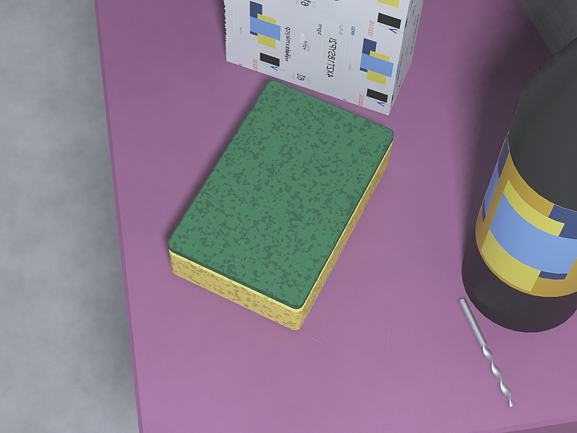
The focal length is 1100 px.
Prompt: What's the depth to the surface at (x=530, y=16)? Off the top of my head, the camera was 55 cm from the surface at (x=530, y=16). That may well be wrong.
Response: About 60.9 cm.

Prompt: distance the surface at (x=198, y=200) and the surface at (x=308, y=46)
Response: Somewhere around 10.2 cm.

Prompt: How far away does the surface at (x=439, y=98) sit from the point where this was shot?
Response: About 58.4 cm from the camera.

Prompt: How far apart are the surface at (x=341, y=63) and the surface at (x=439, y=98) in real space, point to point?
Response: That's roughly 6.3 cm.

